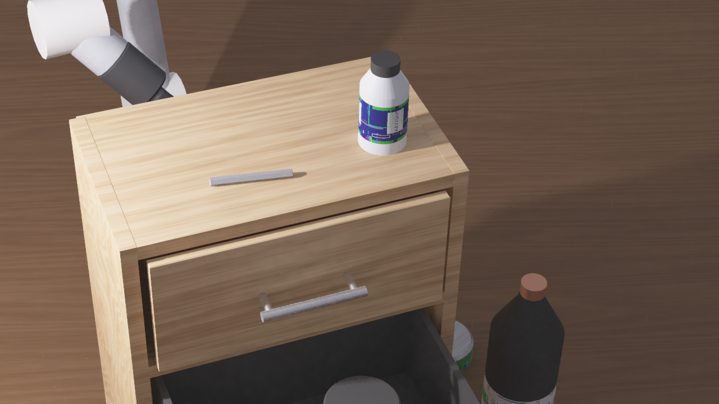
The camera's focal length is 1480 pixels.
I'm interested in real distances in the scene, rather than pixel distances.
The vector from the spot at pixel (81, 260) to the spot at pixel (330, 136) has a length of 0.73 m.
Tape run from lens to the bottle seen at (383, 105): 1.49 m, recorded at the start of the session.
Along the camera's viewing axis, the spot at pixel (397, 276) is 1.56 m out.
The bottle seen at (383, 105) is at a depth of 1.49 m.
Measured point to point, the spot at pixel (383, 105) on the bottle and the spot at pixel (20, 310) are 0.81 m apart.
